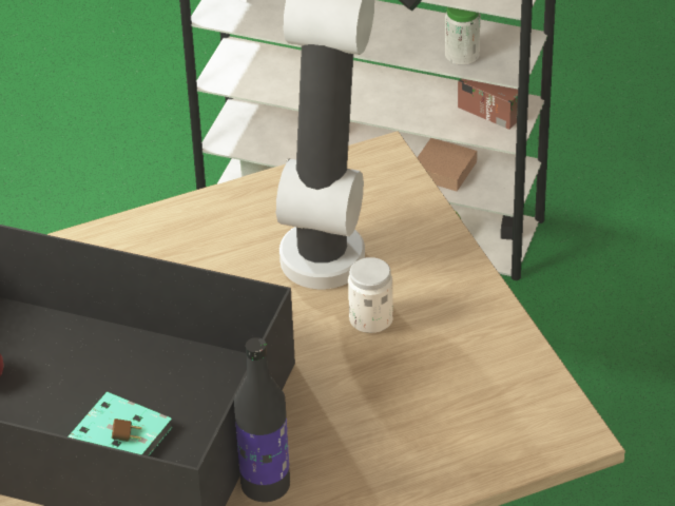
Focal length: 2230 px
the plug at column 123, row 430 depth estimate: 3.5 meters.
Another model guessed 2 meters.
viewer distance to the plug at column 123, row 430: 3.5 meters.
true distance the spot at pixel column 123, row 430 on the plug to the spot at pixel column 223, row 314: 0.3 meters.
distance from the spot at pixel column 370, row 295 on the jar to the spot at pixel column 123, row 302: 0.4 meters.
